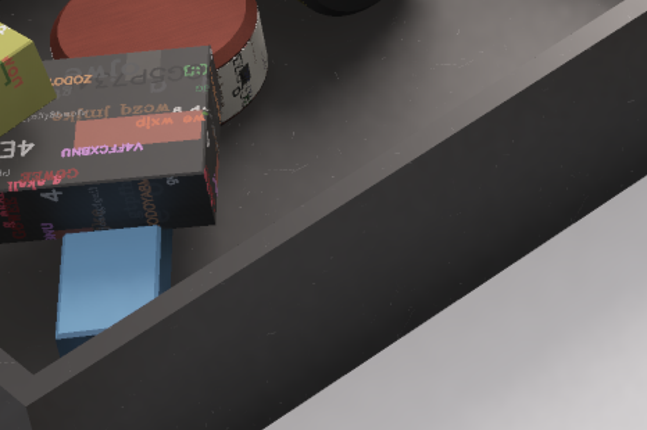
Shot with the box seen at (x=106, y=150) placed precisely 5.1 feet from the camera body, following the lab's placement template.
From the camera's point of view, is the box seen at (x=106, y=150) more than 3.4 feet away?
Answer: yes
